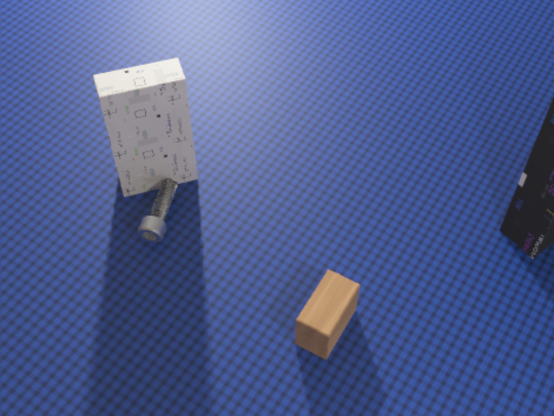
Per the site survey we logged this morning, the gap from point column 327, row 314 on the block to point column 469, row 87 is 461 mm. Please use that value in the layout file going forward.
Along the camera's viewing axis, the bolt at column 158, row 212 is 956 mm out.
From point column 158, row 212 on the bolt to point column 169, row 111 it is 129 mm.
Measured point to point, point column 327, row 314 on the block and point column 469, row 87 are 461 mm apart.
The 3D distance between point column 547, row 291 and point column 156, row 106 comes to 507 mm.
